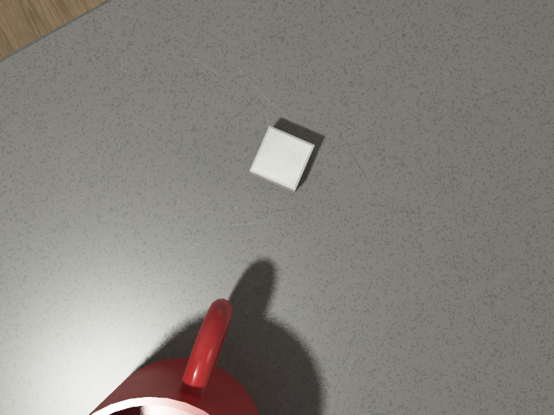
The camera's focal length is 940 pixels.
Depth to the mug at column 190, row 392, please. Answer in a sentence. I'd say 36.5 centimetres.
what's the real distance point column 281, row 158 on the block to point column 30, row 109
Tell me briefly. approx 12.8 centimetres
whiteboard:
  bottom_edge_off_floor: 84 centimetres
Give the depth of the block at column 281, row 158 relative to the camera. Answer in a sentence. I'd say 44 centimetres.
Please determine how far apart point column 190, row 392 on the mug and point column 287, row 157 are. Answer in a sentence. That's roughly 12.7 centimetres.
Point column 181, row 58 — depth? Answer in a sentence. I'd say 46.4 centimetres.
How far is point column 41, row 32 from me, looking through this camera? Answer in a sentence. It's about 124.3 centimetres away.
